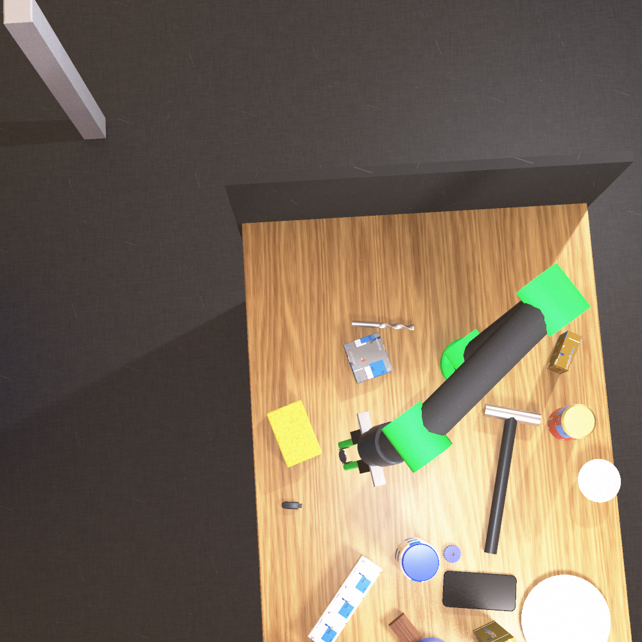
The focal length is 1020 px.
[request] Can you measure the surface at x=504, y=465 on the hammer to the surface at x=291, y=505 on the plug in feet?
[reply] 1.4
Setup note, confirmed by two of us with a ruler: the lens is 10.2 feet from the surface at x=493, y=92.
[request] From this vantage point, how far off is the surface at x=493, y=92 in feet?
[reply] 10.2
